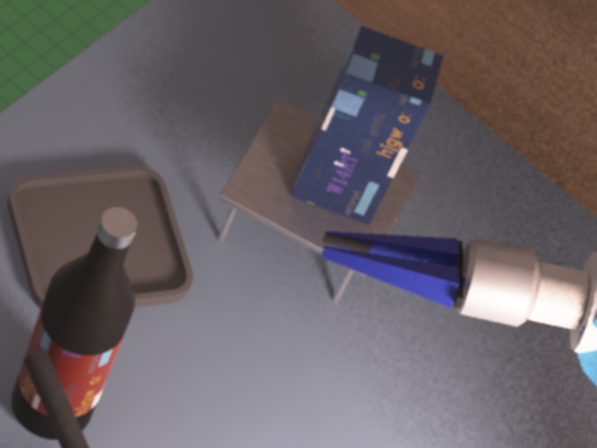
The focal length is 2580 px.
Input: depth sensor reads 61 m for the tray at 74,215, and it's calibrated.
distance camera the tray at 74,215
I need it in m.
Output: It looks closer to 2.5 m, so I'd double-check that 61 m.
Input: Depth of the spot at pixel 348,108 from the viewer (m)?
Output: 2.3 m.
